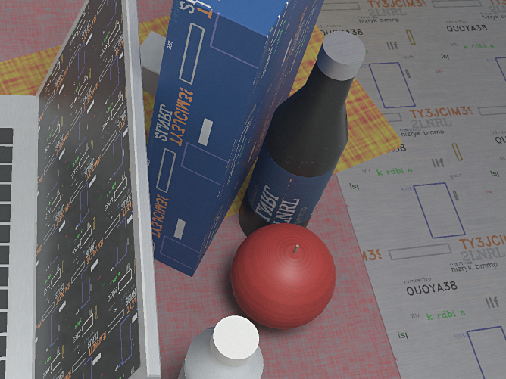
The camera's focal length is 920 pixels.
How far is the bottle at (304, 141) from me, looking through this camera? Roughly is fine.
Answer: 67 cm
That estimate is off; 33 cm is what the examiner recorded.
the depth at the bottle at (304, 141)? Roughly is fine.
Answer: 33 cm
